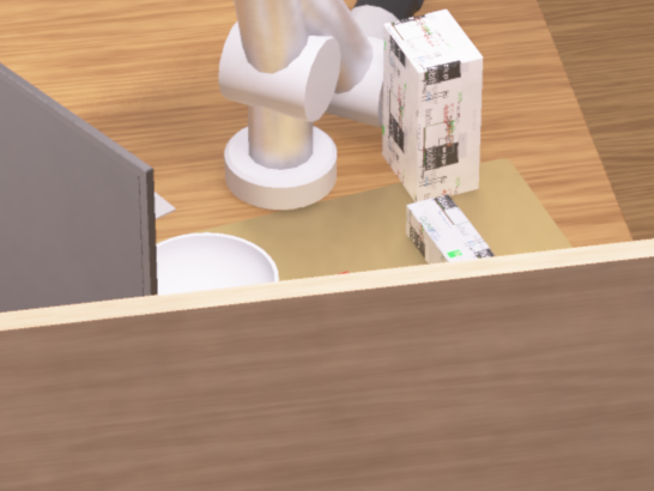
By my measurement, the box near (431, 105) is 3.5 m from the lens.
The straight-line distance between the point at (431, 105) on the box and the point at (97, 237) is 0.6 m.
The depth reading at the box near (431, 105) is 3.5 m.
